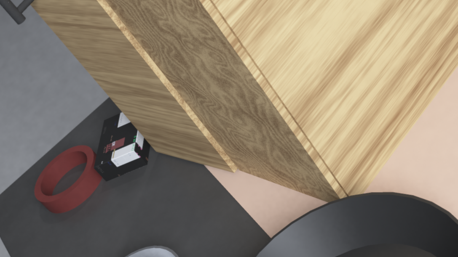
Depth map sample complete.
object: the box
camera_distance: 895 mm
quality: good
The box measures 55 mm across.
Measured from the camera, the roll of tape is 963 mm away.
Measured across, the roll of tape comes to 78 mm.
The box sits 895 mm from the camera.
